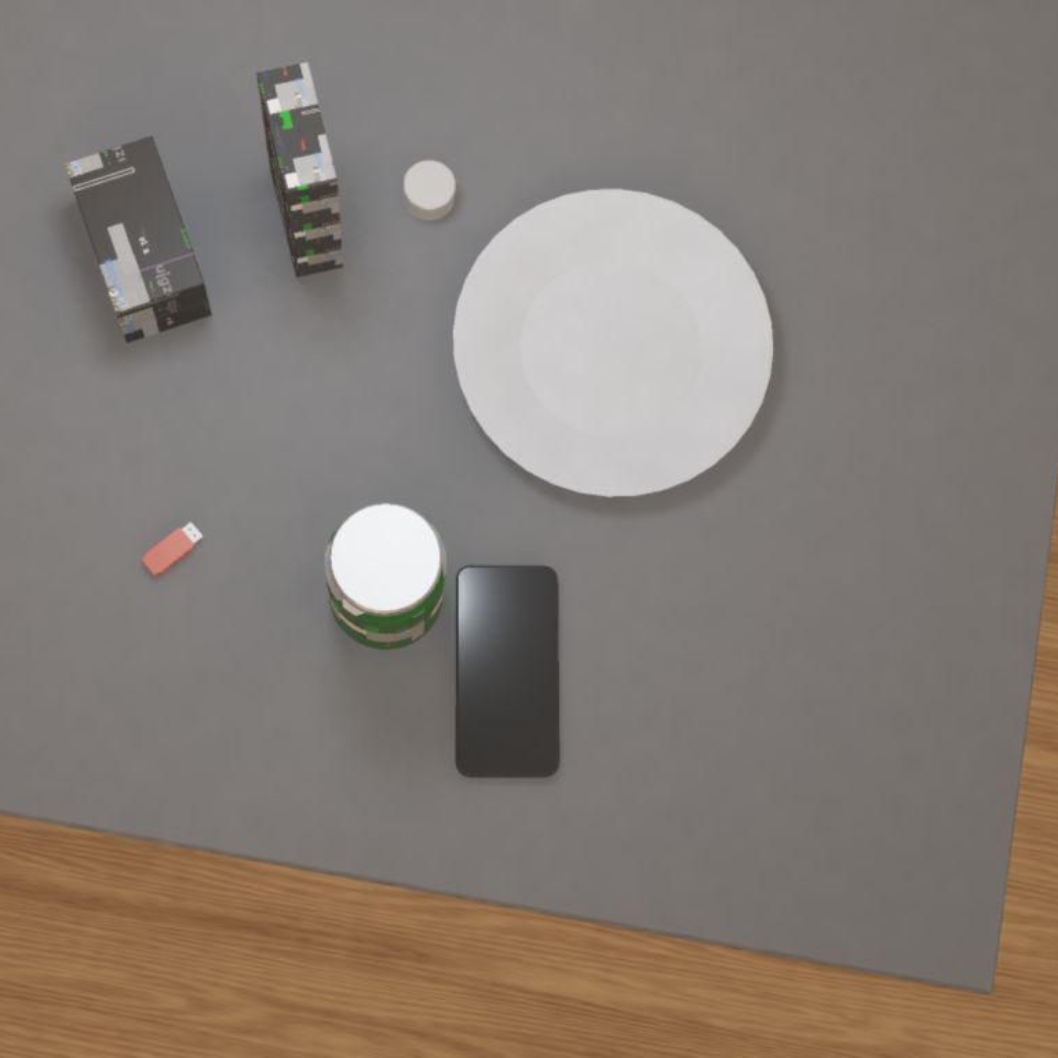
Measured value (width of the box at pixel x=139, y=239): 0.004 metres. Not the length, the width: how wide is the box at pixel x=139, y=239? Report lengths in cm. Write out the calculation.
0.004 metres can't be right, so I'll go by the picture.
Distance from the camera: about 179.6 cm
Edge pixels: (95, 254), (182, 224)
Span in the image = sqrt((182 - 95)^2 + (254 - 224)^2) = 92 px
Focal length: about 2420 px
Physical span = distance from the camera * span in the image / focal length = 179.6 * 92 / 2420 = 6.8 cm
